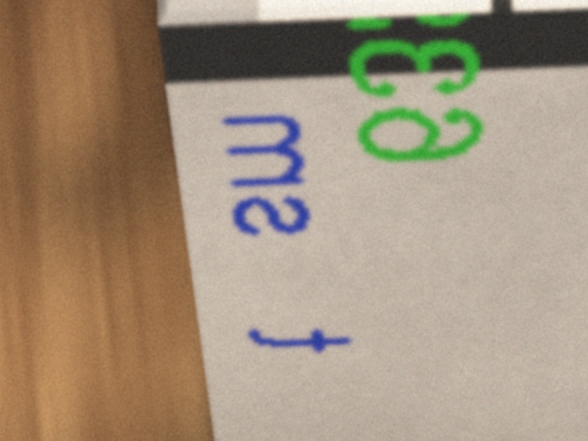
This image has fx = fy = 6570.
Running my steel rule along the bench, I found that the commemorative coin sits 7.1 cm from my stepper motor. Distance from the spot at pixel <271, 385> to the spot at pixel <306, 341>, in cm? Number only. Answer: 0.8
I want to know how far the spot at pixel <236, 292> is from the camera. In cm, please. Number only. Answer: 60.3
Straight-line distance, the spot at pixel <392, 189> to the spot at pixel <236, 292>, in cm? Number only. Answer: 2.1
